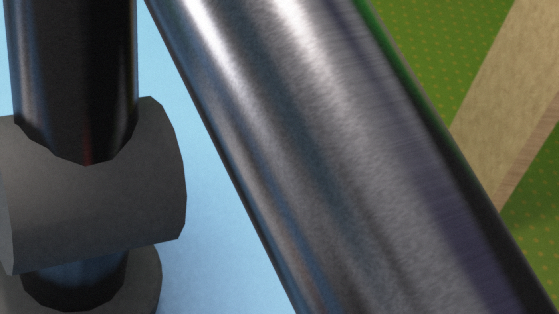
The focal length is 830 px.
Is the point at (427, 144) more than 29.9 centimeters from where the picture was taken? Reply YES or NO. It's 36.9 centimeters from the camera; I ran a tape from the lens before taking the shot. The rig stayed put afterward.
YES
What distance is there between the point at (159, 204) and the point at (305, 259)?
About 37 centimeters
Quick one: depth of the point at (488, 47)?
About 333.4 centimeters
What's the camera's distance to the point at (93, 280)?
About 77.5 centimeters
